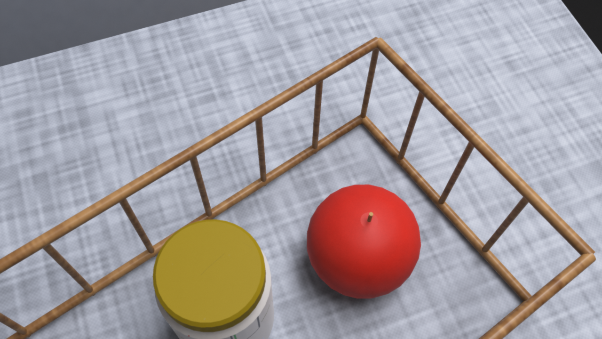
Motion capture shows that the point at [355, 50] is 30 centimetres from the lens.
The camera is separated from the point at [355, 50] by 30 centimetres.
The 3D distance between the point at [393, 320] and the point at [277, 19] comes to 21 centimetres.
